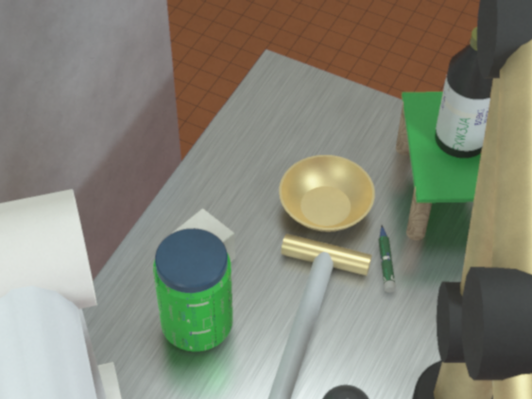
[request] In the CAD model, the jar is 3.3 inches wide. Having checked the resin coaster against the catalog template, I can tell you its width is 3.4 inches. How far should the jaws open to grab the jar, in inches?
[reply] 3.3 inches.
